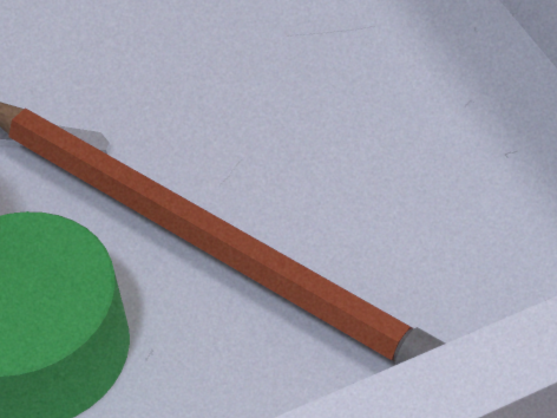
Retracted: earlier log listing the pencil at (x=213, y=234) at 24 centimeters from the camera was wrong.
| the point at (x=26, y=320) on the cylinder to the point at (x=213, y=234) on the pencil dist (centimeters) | 4.6 |
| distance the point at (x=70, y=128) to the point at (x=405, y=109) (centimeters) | 8.1 |
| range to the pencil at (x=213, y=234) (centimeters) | 25.5 |
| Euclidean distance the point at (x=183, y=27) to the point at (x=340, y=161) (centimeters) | 6.1 |
